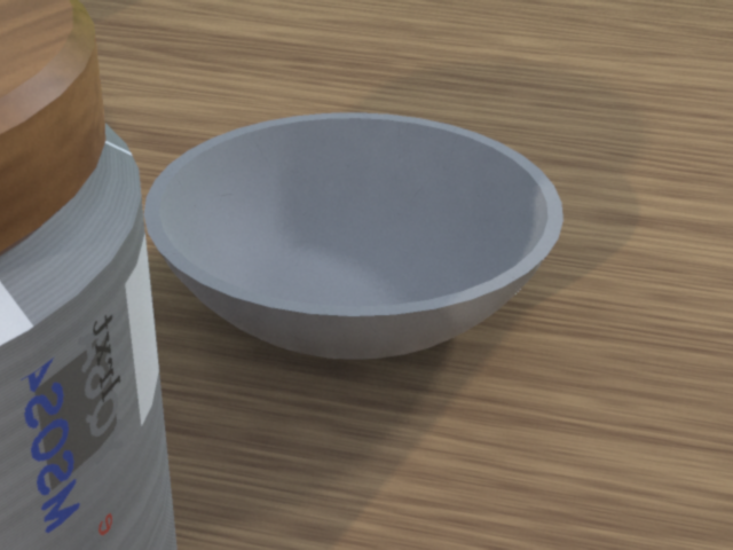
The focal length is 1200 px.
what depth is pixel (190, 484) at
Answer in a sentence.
Pixel (190, 484) sits 20.7 centimetres from the camera.
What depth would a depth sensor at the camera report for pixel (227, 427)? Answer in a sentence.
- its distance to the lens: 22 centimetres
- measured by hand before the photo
Pixel (227, 427) is at a depth of 22 centimetres.
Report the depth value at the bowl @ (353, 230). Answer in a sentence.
In camera coordinates, the bowl @ (353, 230) has a depth of 27.2 centimetres.
